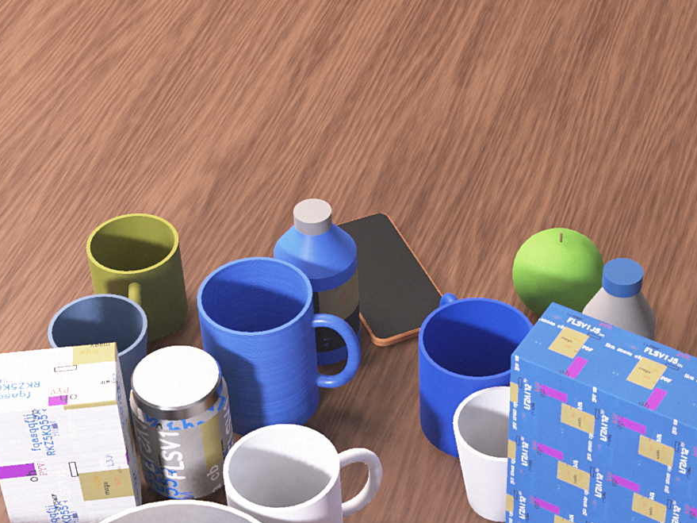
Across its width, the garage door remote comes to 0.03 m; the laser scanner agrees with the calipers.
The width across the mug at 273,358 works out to 0.1 m.
